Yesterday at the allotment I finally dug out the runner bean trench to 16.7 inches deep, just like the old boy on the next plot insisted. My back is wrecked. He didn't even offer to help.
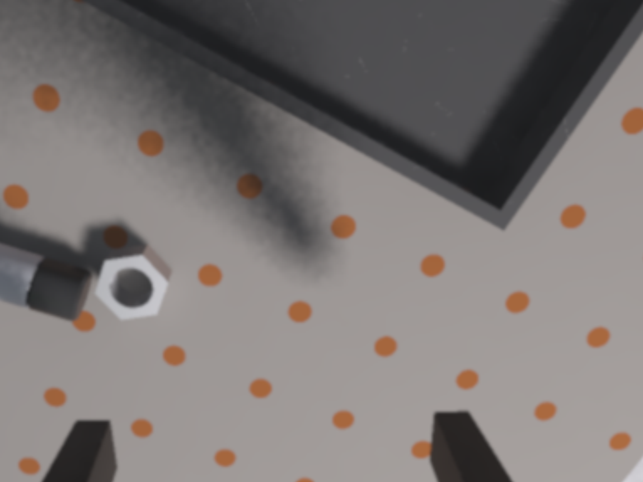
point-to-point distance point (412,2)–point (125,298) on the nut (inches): 4.6
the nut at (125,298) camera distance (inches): 7.3
